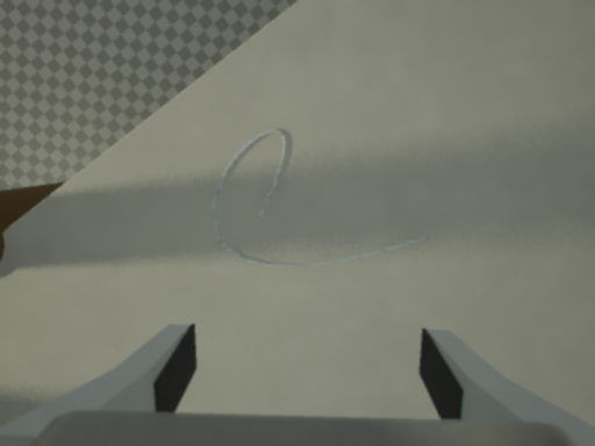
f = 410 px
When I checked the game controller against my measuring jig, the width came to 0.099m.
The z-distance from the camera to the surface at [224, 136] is 0.397m.
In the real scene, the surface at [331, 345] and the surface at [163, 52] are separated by 0.934m, point to point.
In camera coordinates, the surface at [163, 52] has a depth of 1.06m.
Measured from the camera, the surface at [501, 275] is 0.413m away.
